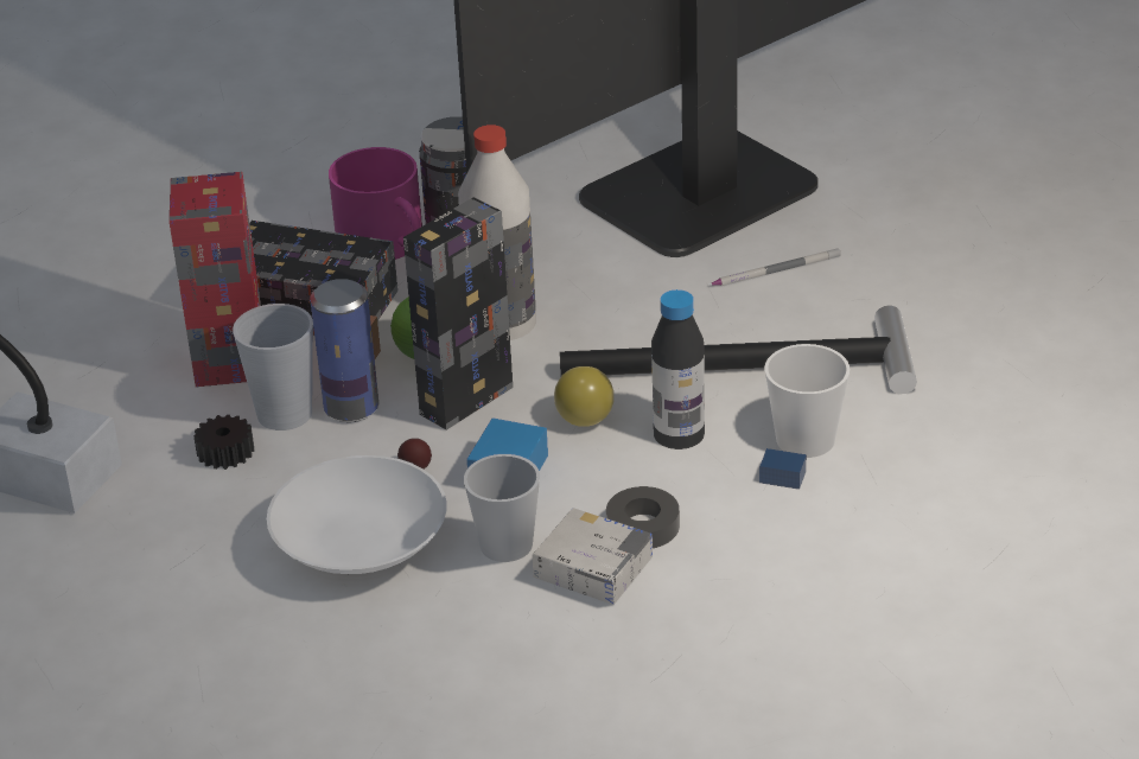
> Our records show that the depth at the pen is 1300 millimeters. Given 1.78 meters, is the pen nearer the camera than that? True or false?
true
